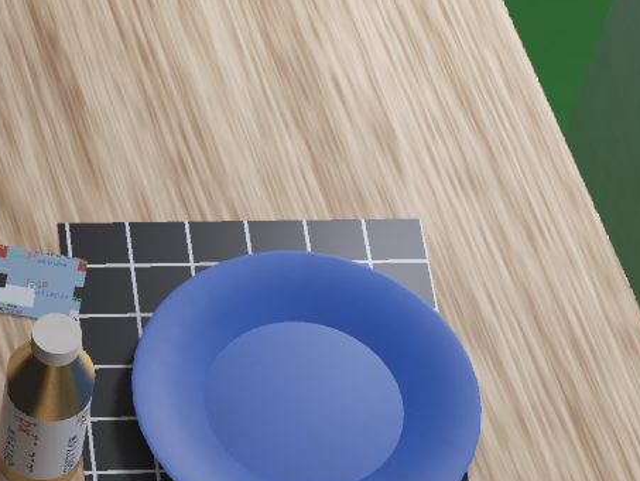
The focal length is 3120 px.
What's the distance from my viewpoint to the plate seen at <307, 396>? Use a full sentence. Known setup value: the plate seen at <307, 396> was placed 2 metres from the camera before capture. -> The camera is separated from the plate seen at <307, 396> by 2 metres.
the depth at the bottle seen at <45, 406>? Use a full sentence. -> The camera depth at the bottle seen at <45, 406> is 1.86 metres.
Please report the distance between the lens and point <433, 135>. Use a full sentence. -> Point <433, 135> sits 2.15 metres from the camera.
